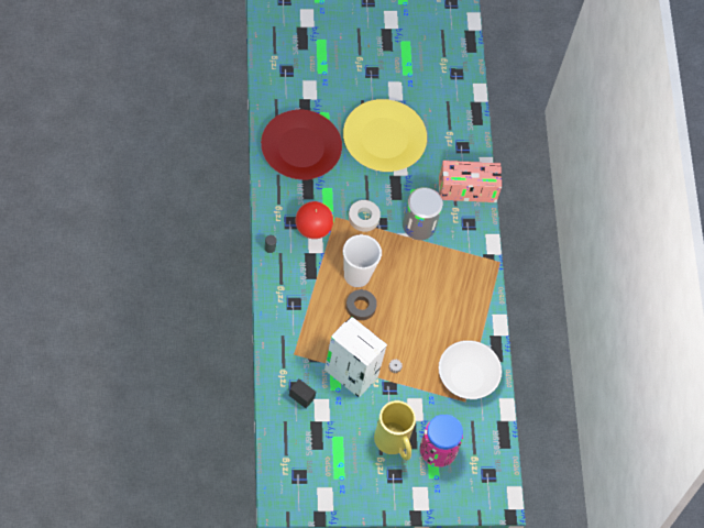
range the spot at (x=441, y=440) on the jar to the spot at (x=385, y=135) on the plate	0.8 m.
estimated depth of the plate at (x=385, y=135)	4.2 m.
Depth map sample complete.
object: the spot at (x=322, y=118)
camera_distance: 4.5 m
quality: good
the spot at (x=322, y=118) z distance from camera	4.5 m.
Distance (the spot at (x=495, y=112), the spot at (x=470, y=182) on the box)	1 m.
